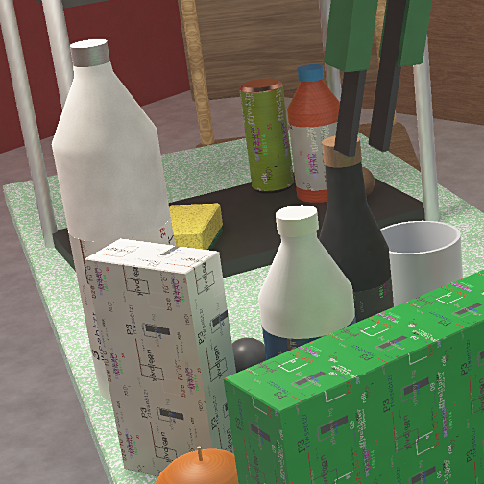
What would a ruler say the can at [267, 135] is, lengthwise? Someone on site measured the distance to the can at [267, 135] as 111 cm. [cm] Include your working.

Distance = 111.0 cm (given)
Opposite edges: (260, 78), (274, 192)
Size in the image = sqrt((274 - 260)^2 + (192 - 78)^2) = 115 px
Focal length ≈ 1220 px
Actual size = distance * size in the image / focal length = 111.0 * 115 / 1220 = 10.5 cm
